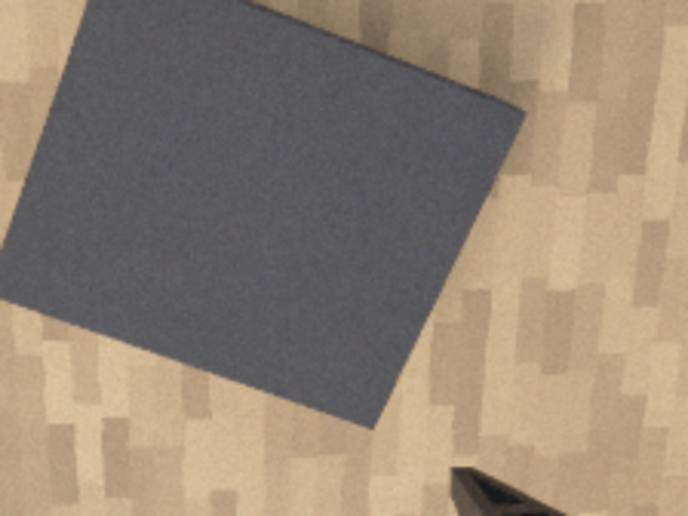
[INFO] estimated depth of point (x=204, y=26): 10 inches
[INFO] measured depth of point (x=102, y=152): 11 inches
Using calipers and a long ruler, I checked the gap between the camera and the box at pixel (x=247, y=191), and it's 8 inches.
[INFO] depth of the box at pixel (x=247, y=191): 8 inches
